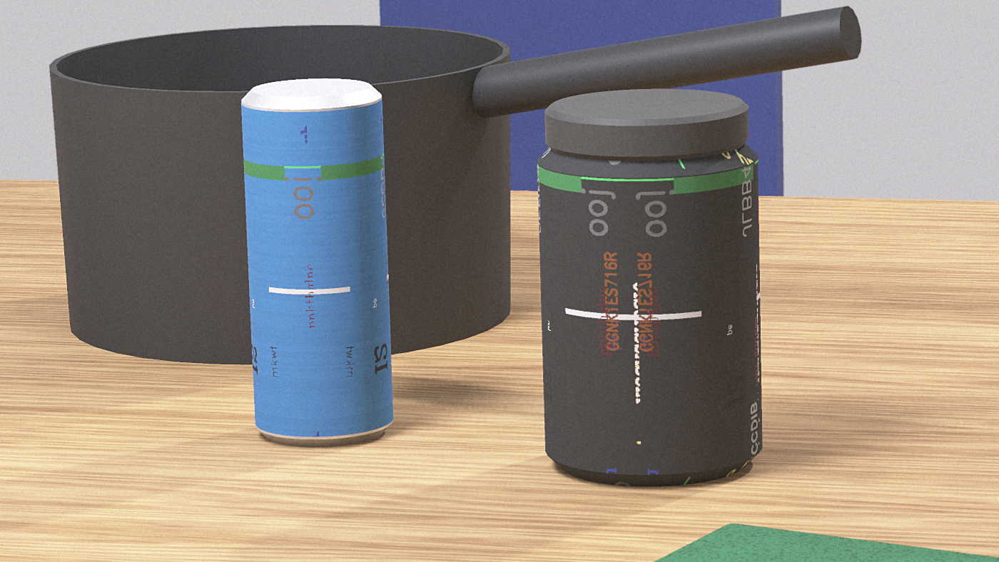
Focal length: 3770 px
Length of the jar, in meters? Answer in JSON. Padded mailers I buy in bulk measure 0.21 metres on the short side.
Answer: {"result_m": 0.15}
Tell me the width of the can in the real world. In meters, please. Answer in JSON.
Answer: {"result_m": 0.05}
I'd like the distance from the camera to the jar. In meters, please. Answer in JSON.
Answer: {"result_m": 1.33}
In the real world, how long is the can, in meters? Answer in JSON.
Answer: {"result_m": 0.14}
